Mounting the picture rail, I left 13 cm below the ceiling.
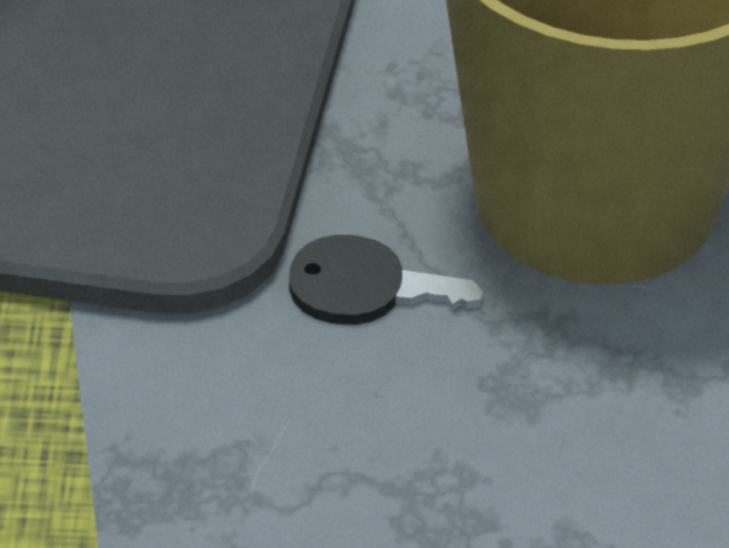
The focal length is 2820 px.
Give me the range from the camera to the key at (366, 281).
Approximately 65.9 cm.
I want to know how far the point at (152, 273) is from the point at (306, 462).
They're about 6.1 cm apart.
